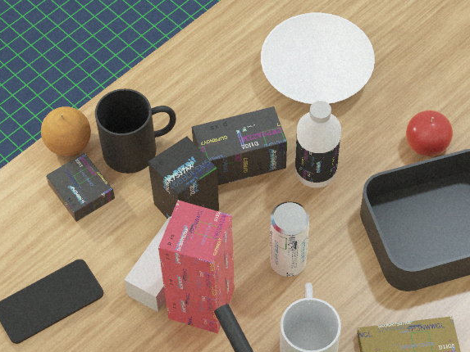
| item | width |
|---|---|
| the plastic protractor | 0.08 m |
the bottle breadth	0.06 m.
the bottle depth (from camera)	1.79 m.
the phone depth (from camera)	1.79 m.
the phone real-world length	0.15 m.
